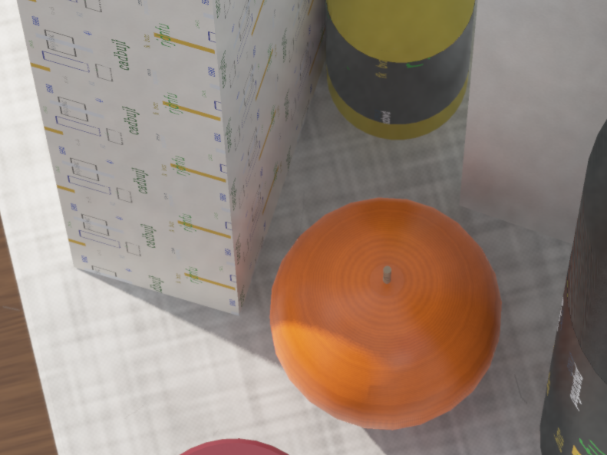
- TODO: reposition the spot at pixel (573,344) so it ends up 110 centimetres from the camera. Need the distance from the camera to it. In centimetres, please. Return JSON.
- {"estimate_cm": 106.9}
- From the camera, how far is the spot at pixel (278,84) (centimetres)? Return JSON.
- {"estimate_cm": 115.1}
